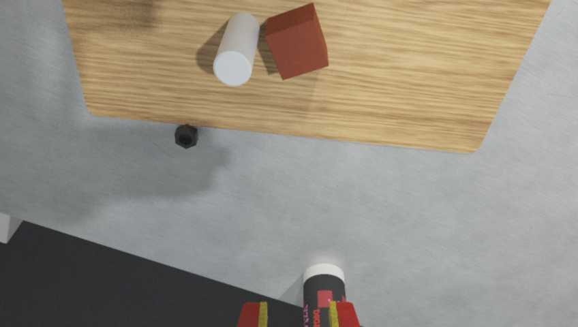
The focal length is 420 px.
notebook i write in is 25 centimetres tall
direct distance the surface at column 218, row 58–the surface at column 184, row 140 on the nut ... 14 centimetres.
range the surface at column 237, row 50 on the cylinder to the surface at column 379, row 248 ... 32 centimetres.
